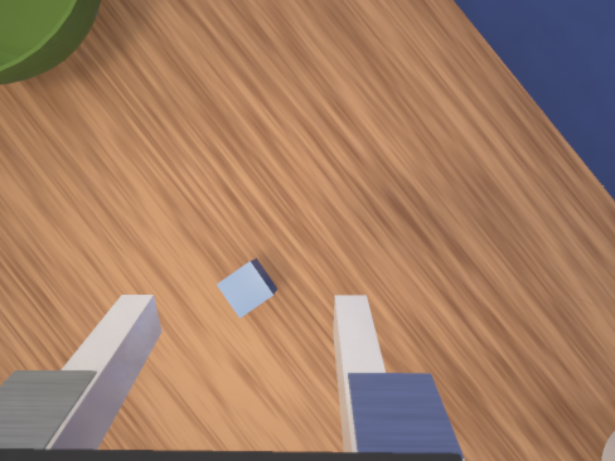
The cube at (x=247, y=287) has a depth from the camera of 27.2 centimeters.
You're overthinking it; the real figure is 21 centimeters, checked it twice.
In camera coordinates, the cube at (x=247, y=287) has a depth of 21 centimeters.
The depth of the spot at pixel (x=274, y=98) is 23.6 centimeters.
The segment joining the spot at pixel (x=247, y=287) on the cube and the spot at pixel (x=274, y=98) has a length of 12.4 centimeters.
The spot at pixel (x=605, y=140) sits 42.8 centimeters from the camera.
